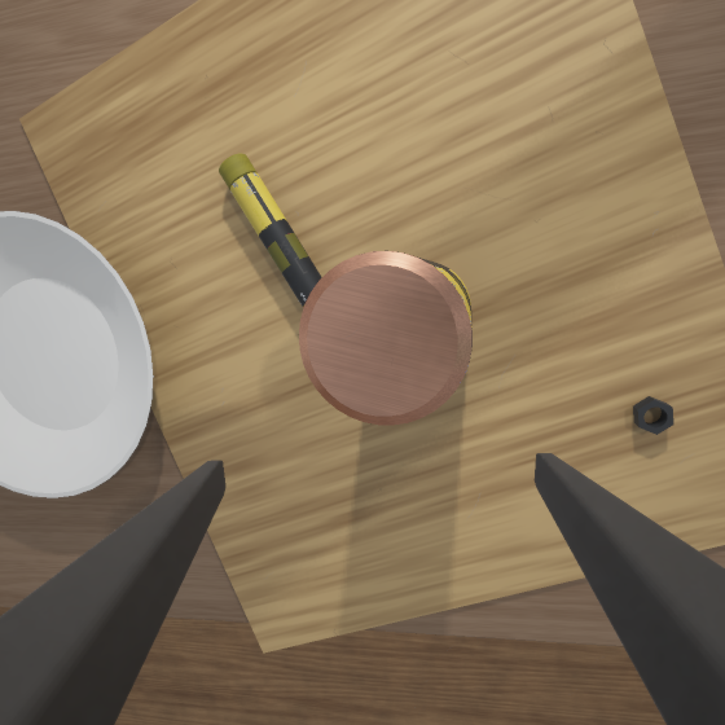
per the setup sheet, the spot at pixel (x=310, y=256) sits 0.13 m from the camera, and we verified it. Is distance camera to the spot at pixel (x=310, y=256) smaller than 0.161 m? yes
